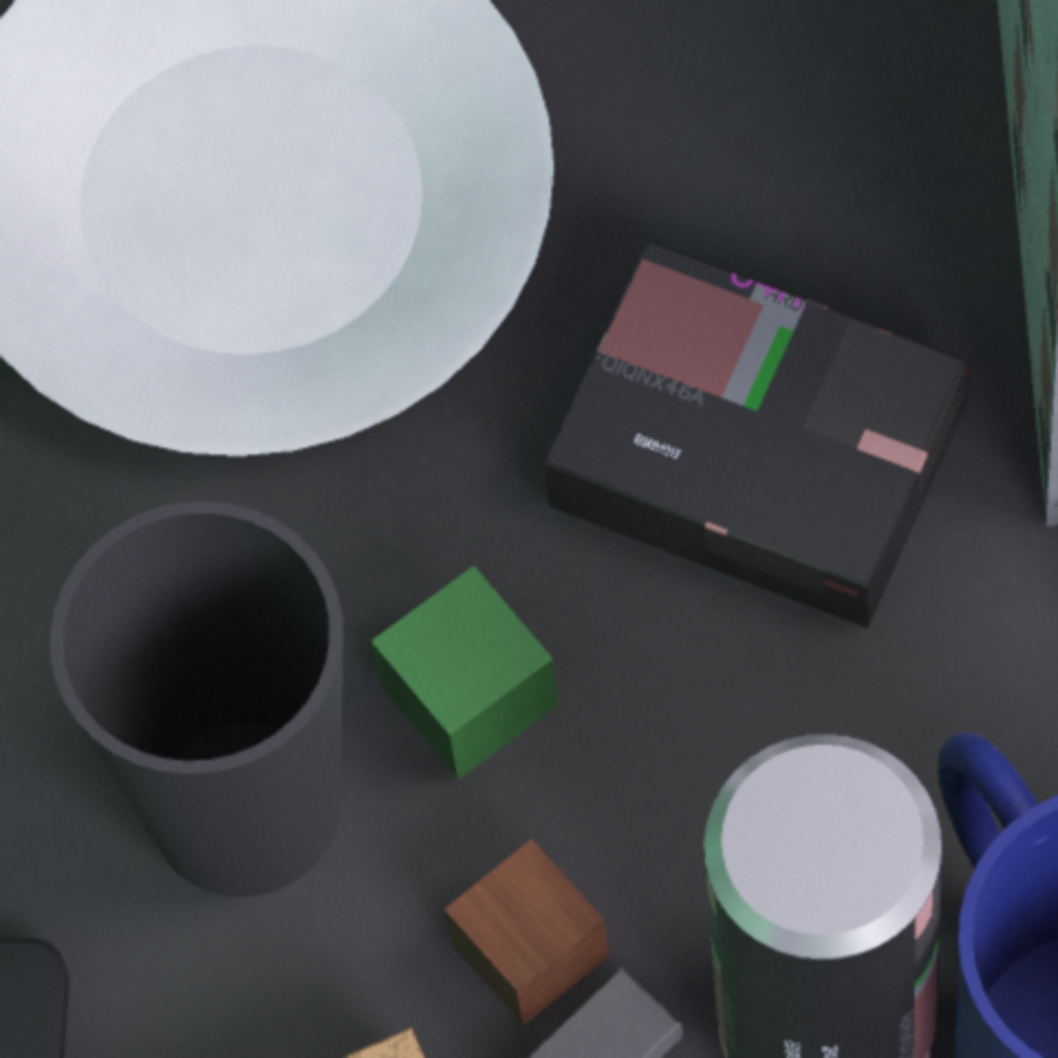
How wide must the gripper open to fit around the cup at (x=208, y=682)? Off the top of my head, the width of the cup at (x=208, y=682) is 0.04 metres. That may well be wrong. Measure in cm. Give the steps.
Depth ≈ 142.3 cm
Opposite edges: (62, 698), (340, 698)
Size in the image = 340 - 62 = 278 px
Focal length ≈ 6220 px
Physical size = depth × size in the image / focal length = 142.3 × 278 / 6220 = 6.4 cm
